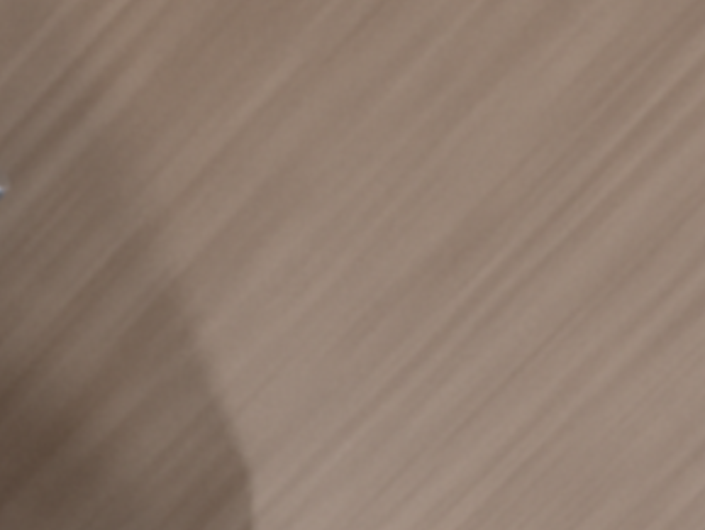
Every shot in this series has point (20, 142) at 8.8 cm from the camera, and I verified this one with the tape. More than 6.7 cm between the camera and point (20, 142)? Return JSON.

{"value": true}

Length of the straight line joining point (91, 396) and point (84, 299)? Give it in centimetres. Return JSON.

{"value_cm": 0.7}

